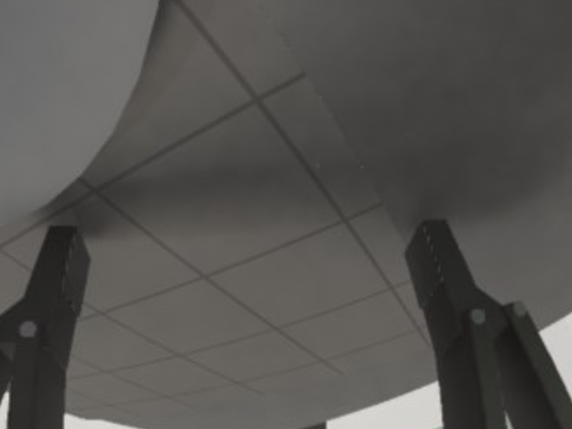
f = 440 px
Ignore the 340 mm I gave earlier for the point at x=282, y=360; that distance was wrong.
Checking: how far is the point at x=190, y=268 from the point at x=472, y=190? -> About 101 mm.
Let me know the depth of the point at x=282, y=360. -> About 229 mm.
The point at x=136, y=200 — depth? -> About 123 mm.
